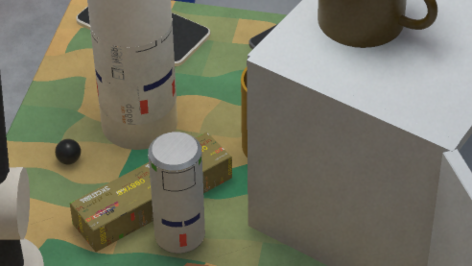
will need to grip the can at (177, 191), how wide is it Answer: It measures about 0.05m.
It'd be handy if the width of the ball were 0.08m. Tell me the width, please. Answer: Around 0.03m, I'd say.
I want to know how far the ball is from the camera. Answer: I'd estimate 1.41m.
